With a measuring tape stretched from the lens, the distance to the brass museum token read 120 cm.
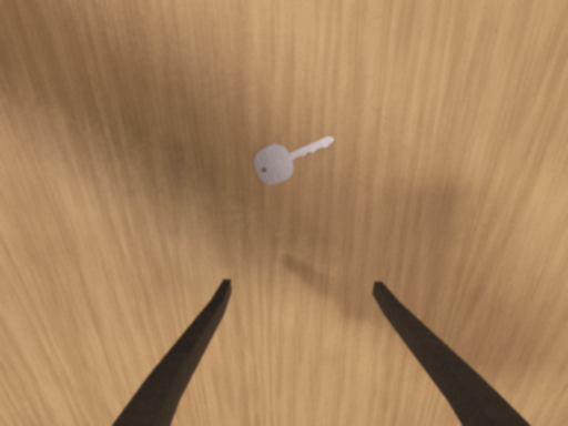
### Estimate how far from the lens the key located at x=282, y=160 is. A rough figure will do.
16 cm

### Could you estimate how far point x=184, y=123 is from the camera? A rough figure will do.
16 cm

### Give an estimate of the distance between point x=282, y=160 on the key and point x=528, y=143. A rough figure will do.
19 cm

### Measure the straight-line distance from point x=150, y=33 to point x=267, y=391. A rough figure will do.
34 cm

